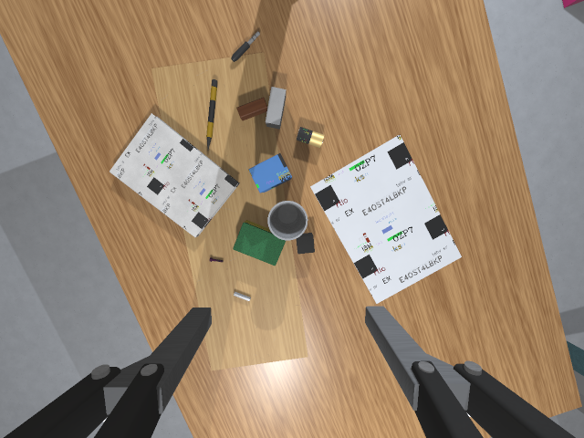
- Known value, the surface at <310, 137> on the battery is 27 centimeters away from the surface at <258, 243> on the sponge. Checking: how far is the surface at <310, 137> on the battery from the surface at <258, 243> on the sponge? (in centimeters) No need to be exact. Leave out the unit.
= 27
